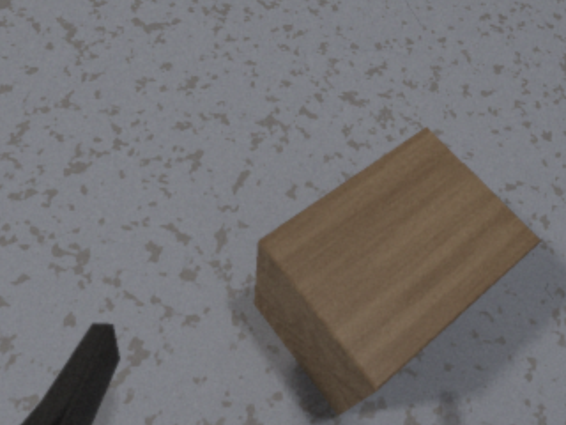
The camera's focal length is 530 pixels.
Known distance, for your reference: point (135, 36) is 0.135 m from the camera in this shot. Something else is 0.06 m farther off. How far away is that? 0.195 m
